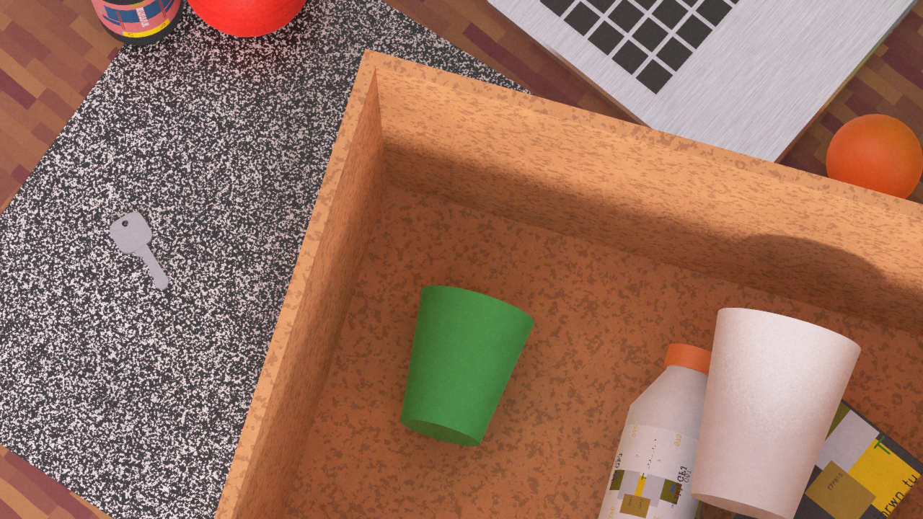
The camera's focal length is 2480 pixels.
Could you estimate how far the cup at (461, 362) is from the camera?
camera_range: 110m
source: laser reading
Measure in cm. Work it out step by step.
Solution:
110m can't be right, so I'll go by the picture.
Actual size ≈ 8.9 cm
Edges: (434, 438), (481, 294)
Apparent size = √((481 − 434)² + (438 − 294)²) = 151 px
Depth = focal length × actual size ÷ apparent size = 2480 × 8.9 ÷ 151 = 146.2 cm
